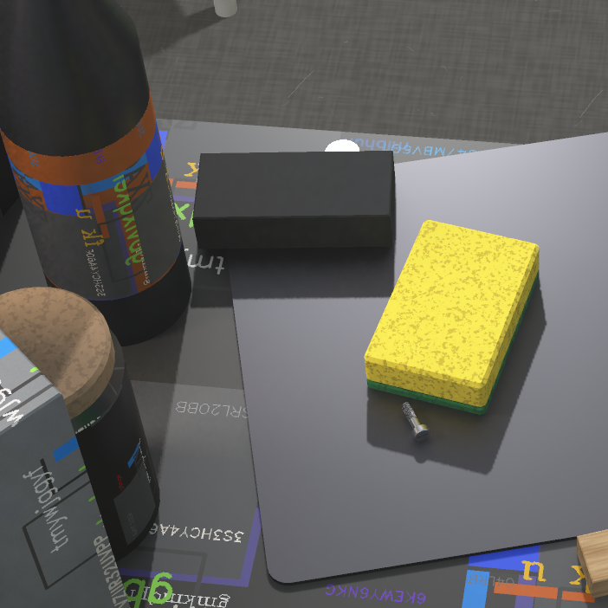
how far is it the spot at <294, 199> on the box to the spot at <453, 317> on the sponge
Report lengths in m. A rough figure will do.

0.12

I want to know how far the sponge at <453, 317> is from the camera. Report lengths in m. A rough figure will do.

1.05

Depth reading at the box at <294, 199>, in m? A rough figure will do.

1.1

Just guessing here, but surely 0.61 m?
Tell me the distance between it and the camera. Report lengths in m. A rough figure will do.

1.1

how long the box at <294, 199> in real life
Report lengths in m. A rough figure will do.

0.11

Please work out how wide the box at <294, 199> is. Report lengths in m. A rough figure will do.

0.06

